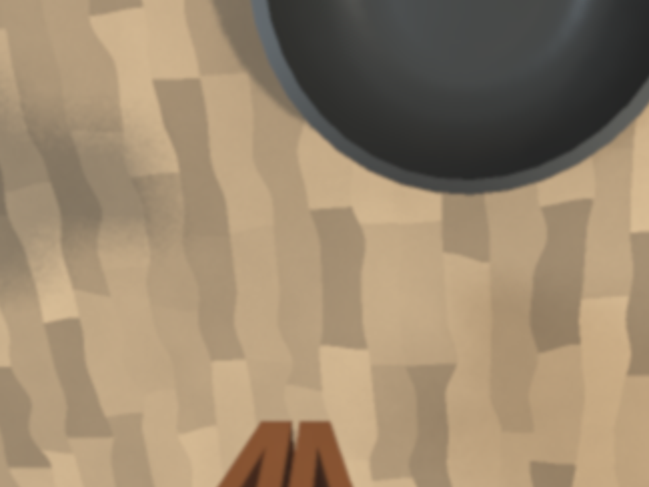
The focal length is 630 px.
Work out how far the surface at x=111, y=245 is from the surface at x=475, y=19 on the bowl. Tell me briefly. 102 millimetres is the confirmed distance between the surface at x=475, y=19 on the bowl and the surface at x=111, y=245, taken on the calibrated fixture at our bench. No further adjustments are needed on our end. According to the information above, 102 millimetres.
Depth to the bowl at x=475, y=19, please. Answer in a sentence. It's 130 millimetres away.
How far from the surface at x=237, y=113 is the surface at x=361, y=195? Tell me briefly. 34 millimetres
